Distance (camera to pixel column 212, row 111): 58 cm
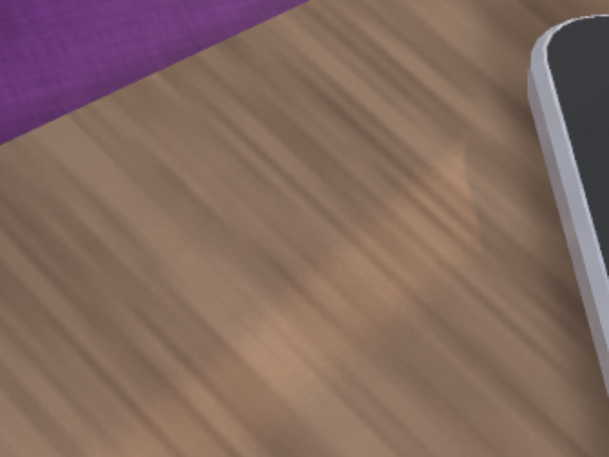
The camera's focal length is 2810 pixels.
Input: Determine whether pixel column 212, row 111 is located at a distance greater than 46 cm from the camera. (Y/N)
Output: Y.
